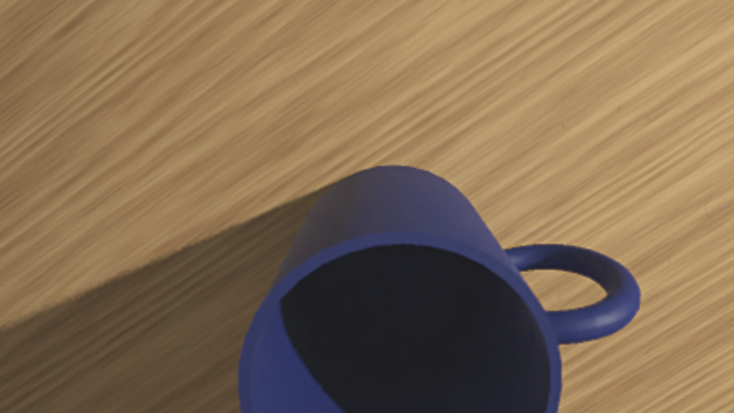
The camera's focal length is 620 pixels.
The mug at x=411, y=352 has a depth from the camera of 25.8 centimeters.
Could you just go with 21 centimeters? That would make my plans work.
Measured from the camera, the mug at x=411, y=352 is 25.8 centimeters away.
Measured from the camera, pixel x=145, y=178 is 25.7 centimeters away.
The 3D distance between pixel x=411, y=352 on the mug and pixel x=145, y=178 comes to 13.1 centimeters.
